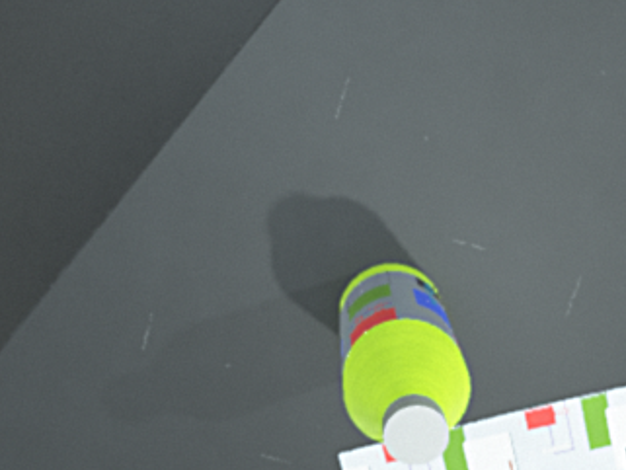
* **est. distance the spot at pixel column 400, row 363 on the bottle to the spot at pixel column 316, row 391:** 16.1 centimeters
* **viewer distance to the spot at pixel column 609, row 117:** 56.3 centimeters
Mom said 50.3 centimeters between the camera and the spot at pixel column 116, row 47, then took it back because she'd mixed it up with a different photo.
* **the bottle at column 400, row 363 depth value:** 45.7 centimeters
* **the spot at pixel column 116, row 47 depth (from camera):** 133.4 centimeters
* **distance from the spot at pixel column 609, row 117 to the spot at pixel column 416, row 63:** 12 centimeters
